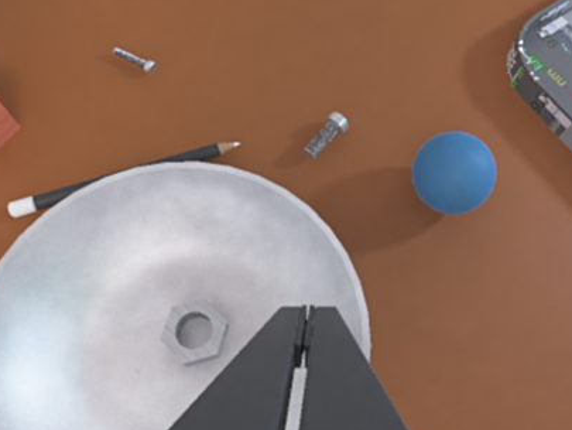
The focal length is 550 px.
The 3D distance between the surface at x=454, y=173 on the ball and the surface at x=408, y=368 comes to 3.8 inches.
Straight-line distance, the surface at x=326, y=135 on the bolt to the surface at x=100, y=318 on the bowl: 5.7 inches.
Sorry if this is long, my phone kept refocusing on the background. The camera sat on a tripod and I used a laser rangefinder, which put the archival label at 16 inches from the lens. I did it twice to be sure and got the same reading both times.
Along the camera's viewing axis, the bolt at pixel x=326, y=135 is 11.7 inches out.
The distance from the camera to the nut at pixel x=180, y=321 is 10.1 inches.
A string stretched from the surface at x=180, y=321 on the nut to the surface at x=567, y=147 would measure 9.3 inches.
